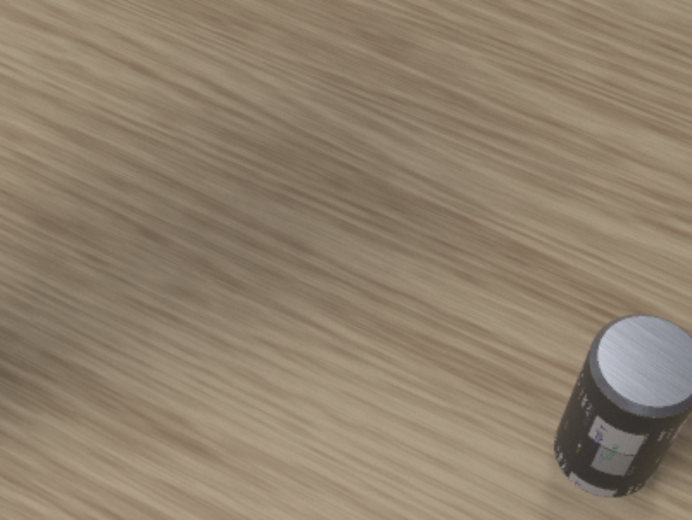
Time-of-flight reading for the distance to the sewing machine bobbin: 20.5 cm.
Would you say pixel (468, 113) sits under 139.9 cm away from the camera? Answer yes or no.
yes

